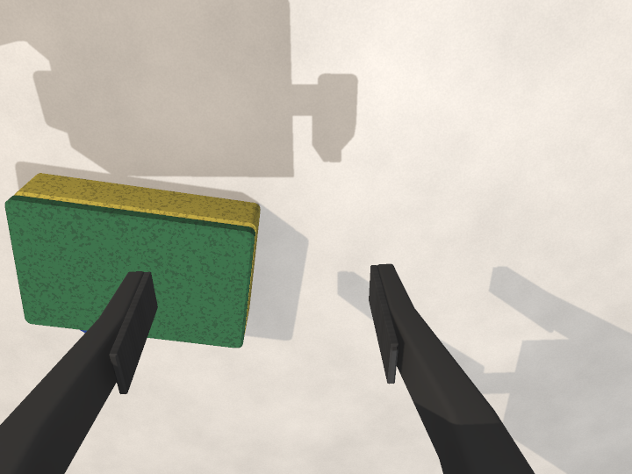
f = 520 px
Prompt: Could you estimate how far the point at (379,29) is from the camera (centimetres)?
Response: 18.9

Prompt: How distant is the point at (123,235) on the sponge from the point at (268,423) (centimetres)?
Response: 15.4

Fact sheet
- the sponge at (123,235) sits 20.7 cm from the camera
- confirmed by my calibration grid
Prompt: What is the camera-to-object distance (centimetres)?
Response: 20.7

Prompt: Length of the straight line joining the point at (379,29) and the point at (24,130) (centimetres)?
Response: 15

